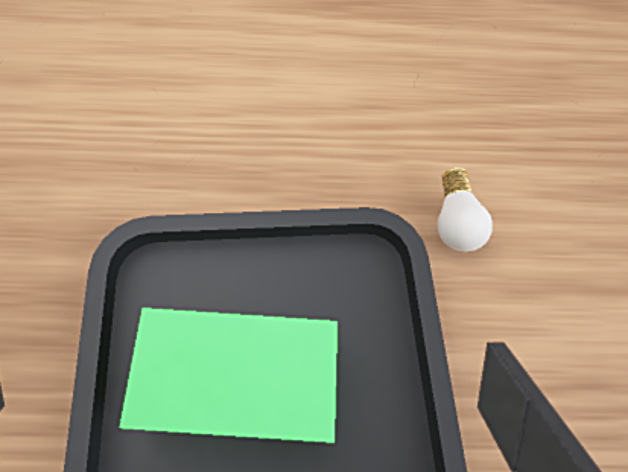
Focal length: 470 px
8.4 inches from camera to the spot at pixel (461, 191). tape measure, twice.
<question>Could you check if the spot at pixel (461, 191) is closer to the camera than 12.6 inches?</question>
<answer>Yep</answer>
